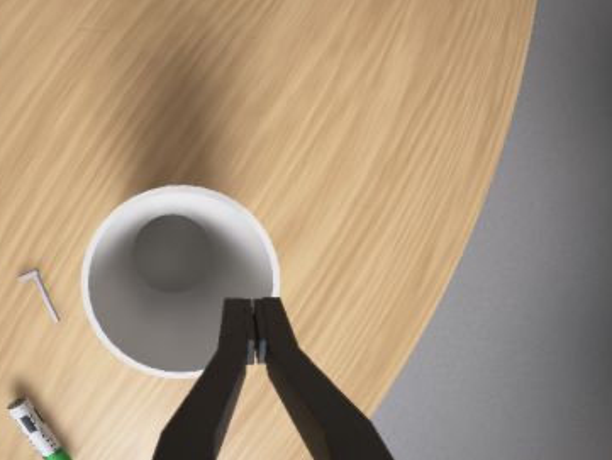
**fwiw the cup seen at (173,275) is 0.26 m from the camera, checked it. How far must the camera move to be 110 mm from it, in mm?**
150 mm.

